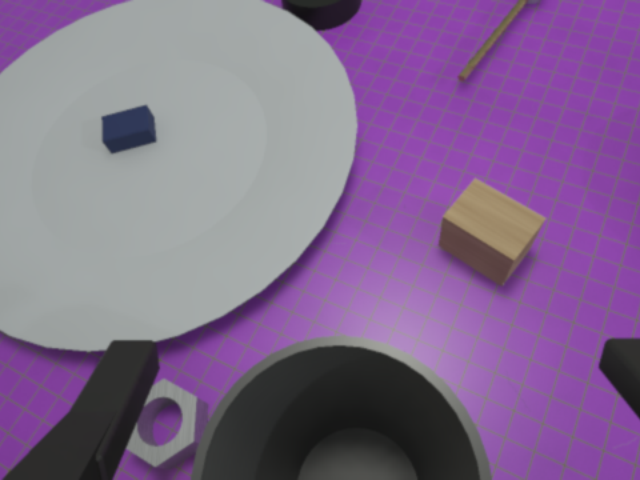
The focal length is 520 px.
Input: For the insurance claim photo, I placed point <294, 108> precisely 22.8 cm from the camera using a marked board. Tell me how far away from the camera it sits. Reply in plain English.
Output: That's given as 22.8 cm.
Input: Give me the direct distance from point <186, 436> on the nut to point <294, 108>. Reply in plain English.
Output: I get 13.9 cm.
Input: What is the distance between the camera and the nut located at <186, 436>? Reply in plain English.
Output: 16.4 cm from the camera.
